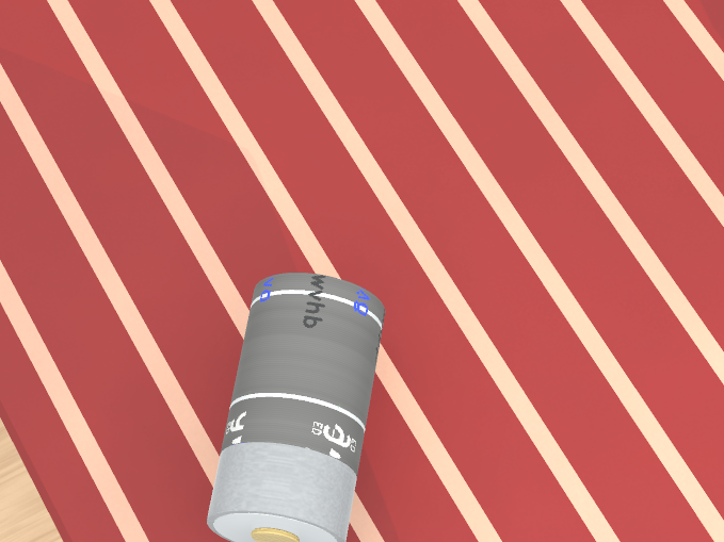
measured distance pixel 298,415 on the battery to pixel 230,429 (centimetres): 1.8
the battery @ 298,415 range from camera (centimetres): 42.8
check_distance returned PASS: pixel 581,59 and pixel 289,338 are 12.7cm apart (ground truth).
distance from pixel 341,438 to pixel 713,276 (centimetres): 11.2
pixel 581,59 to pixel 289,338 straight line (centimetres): 12.7
